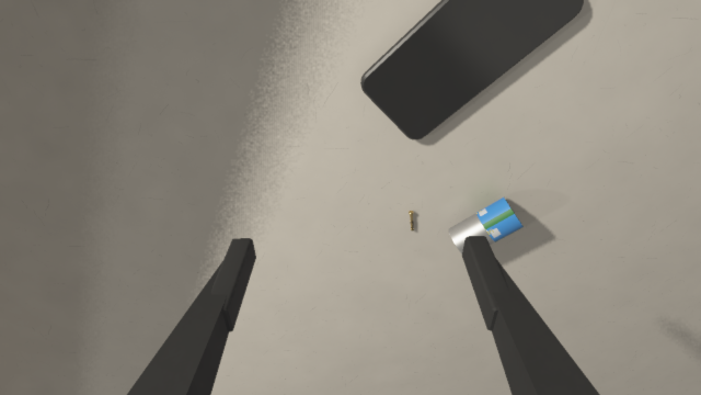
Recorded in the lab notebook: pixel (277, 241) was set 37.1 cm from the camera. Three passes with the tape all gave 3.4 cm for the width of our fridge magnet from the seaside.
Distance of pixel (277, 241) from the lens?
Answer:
37.1 cm.
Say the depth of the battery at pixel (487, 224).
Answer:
34 cm.
